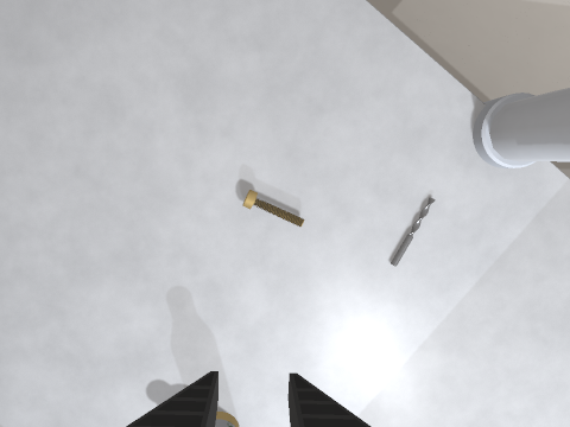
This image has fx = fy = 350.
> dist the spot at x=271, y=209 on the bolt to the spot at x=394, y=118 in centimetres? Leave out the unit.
19.3
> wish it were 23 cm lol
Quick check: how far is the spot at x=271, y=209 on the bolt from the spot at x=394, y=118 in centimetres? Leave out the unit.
19.3
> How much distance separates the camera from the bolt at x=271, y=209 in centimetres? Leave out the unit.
43.1
